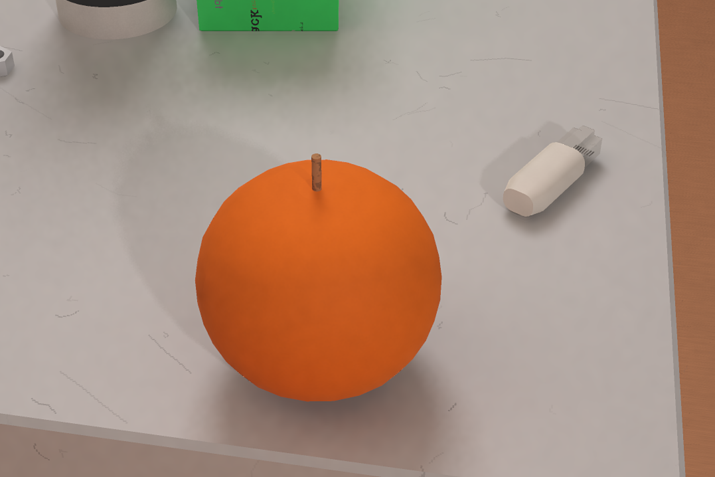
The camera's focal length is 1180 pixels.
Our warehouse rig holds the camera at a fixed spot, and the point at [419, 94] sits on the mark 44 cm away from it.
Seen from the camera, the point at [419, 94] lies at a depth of 44 cm.
